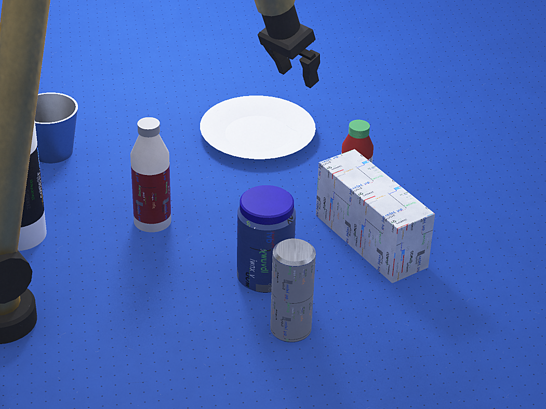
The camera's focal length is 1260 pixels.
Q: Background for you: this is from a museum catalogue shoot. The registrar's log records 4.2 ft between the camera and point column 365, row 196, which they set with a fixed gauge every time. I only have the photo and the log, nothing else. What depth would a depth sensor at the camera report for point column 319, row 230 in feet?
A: Around 4.4 ft
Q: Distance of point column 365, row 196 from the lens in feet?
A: 4.2 ft
